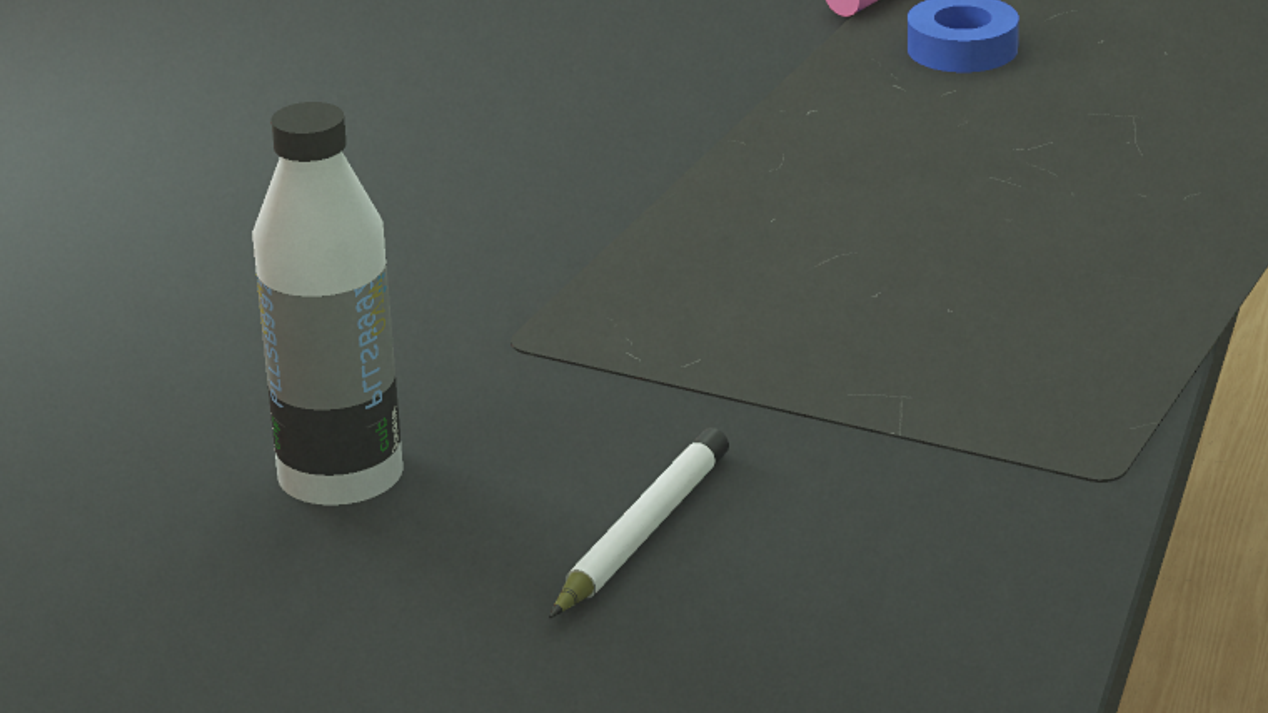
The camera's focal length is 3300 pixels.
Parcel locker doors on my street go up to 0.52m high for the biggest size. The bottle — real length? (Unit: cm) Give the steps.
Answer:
Distance from the camera ≈ 139.8 cm
Endpoints: (306, 102), (342, 503)
Size in pixels = √((342 − 306)² + (503 − 102)²) = 403 px
Real size = distance from the camera × size in pixels ÷ focal length = 139.8 × 403 ÷ 3300 = 17.1 cm
